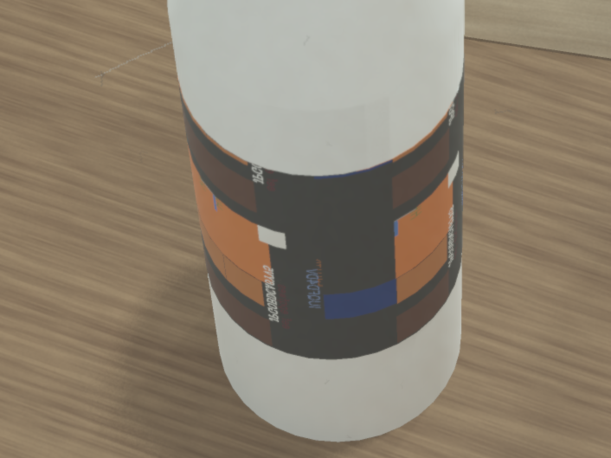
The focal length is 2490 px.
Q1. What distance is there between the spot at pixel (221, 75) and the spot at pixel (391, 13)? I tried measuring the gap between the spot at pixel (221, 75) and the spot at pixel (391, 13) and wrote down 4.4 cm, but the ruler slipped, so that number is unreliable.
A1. It's about 3.7 cm.

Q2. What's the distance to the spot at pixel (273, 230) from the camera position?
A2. 52.6 cm from the camera.

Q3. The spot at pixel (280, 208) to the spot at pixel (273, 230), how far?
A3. About 1 cm, straight-line.

